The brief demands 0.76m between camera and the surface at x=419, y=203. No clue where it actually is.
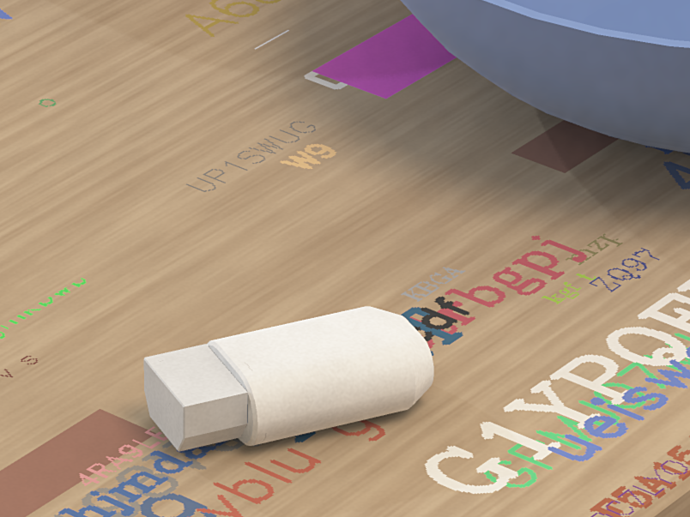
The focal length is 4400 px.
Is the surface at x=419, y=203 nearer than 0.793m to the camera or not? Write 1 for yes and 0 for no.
0
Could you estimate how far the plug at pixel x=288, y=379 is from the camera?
Relative to the camera, the plug at pixel x=288, y=379 sits at a depth of 0.87m.
